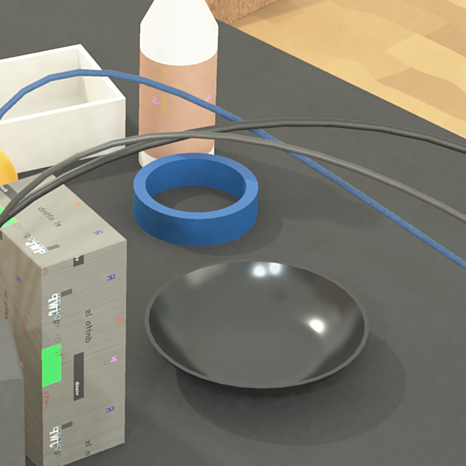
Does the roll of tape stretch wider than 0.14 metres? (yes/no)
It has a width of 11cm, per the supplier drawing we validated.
no
